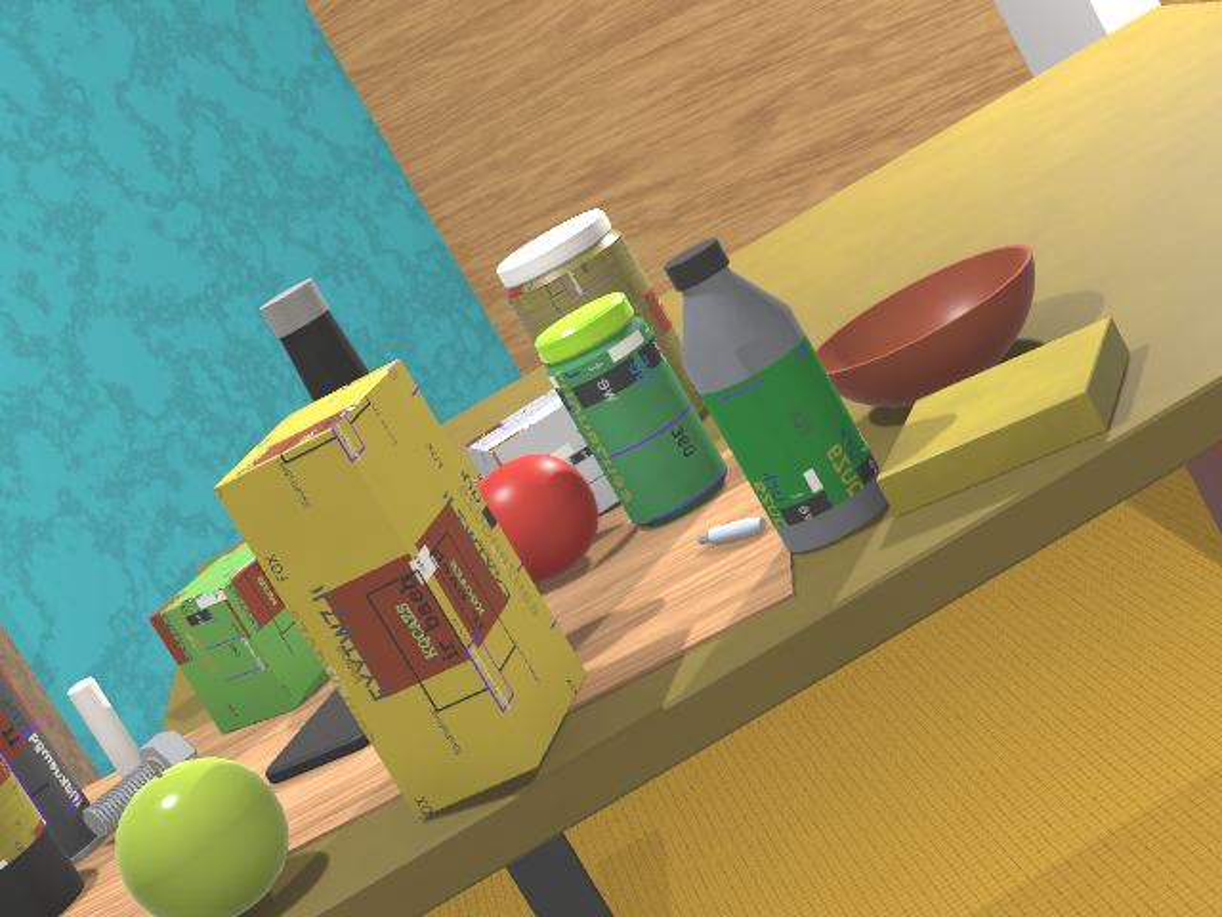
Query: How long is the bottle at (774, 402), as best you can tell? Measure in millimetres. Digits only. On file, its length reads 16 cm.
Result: 160
